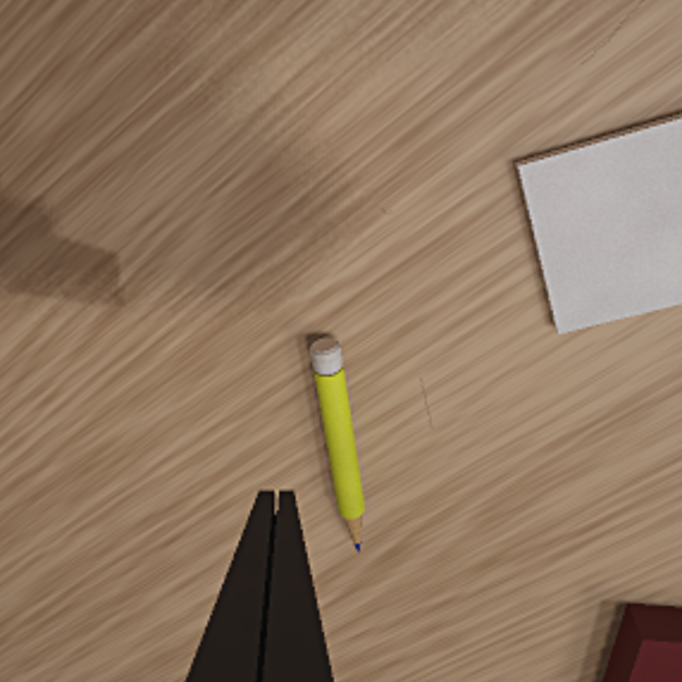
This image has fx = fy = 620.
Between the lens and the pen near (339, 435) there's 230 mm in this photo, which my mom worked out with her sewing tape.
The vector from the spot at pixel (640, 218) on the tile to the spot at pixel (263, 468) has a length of 162 mm.
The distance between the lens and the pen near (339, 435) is 230 mm.
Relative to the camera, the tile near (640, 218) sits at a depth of 189 mm.
